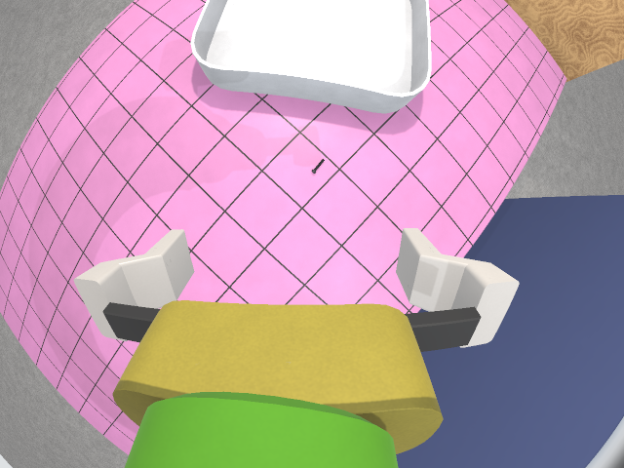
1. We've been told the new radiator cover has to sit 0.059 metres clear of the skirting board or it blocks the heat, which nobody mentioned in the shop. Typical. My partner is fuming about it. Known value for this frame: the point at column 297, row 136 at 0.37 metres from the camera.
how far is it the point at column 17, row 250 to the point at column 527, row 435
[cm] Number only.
118.2
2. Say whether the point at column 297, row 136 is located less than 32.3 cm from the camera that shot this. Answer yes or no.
No
